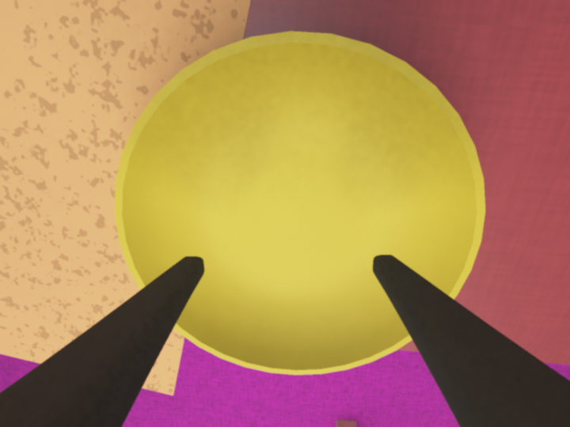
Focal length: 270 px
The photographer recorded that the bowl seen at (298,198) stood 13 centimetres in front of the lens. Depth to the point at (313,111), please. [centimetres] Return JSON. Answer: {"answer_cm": 11}
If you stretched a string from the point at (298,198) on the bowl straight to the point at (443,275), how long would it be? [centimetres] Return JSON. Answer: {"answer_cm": 7}
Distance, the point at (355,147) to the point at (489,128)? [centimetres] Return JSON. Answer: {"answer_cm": 6}
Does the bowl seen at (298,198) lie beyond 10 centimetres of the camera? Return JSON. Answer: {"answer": true}
